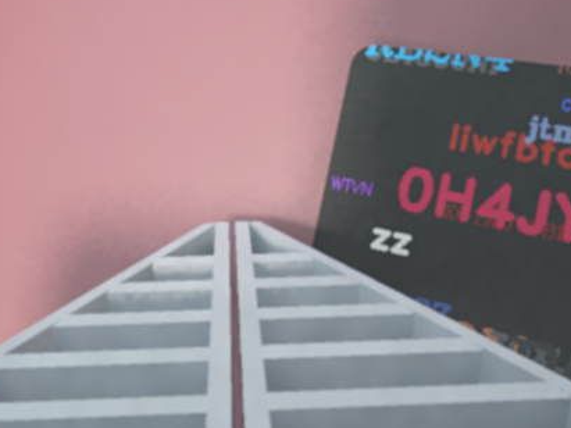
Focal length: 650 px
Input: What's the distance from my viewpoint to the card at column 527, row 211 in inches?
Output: 3.4 inches
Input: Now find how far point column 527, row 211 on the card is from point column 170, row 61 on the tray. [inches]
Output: 2.3 inches
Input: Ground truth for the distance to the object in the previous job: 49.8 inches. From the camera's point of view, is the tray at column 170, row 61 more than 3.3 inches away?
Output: yes
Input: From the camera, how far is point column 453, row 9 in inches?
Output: 3.6 inches
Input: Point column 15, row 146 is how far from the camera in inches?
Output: 4.3 inches
